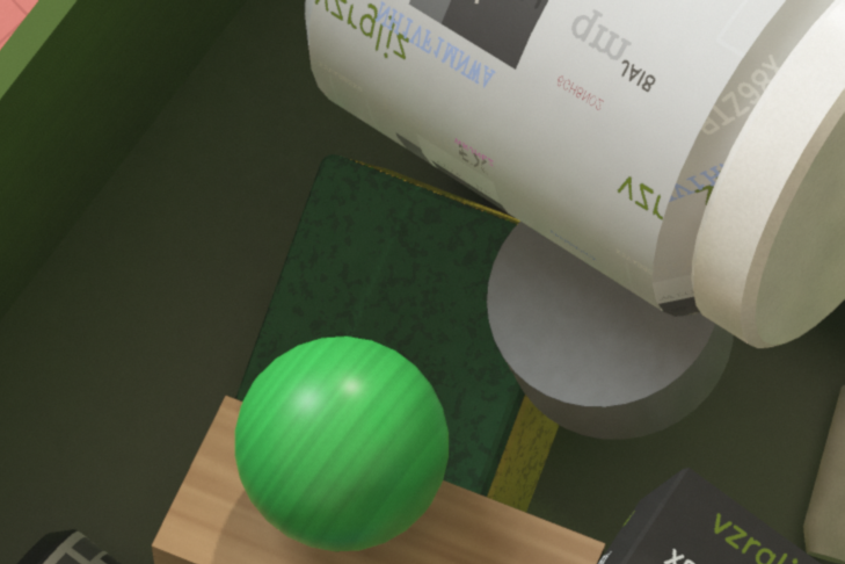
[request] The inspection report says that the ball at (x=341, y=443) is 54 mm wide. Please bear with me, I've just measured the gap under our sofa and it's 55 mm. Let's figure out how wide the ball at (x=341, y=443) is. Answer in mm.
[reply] 54
